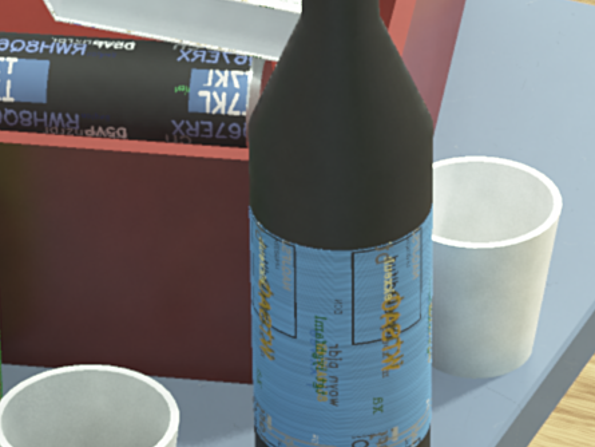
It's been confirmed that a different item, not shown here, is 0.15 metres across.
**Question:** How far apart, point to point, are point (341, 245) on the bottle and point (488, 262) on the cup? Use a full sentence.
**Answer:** Going straight from point (341, 245) on the bottle to point (488, 262) on the cup covers 0.15 metres.

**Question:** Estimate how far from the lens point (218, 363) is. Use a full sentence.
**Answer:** The distance from the camera to point (218, 363) is 1.74 metres.

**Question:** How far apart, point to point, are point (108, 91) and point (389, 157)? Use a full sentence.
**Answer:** Measured in 3D, the distance from point (108, 91) to point (389, 157) is 0.27 metres.

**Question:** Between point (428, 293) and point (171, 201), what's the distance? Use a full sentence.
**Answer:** The straight-line distance between point (428, 293) and point (171, 201) is 0.15 metres.

